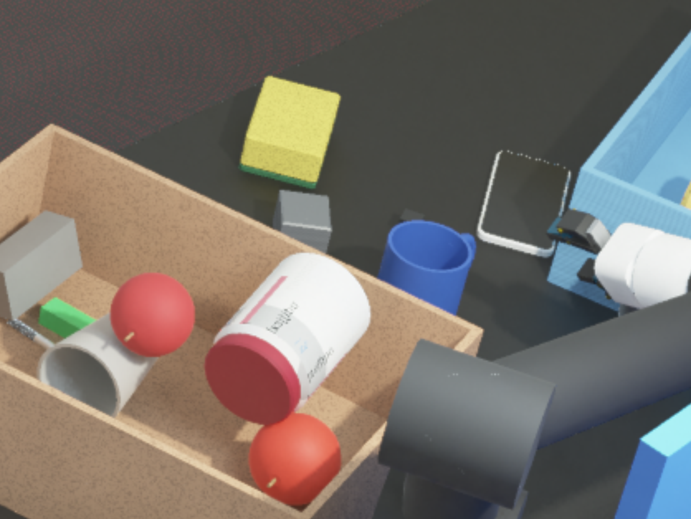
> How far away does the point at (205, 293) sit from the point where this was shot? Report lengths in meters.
~2.61 metres
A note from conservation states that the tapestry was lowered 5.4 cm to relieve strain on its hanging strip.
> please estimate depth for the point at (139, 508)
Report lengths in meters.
~2.34 metres
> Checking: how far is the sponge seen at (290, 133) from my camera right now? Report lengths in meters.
~2.83 metres
